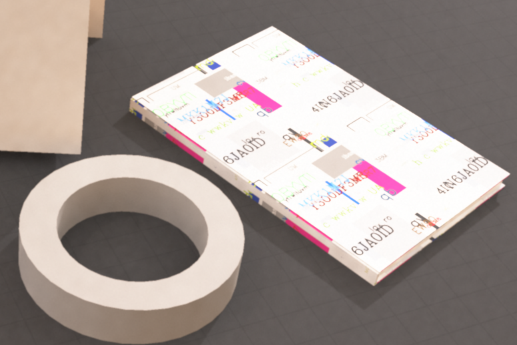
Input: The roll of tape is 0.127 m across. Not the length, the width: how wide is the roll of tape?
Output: 0.127 m
